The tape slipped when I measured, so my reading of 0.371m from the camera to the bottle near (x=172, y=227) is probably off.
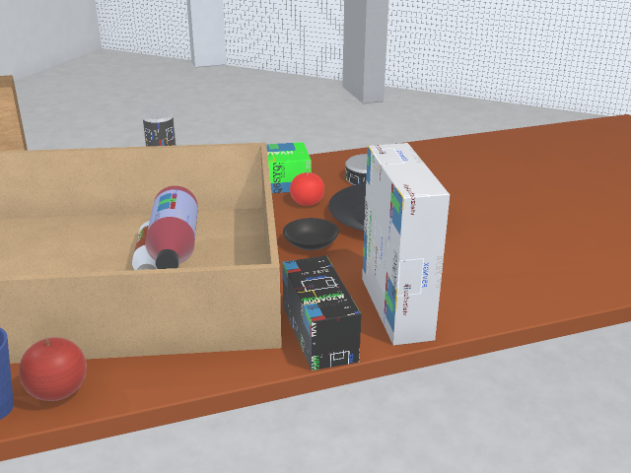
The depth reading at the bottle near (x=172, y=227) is 1.003m.
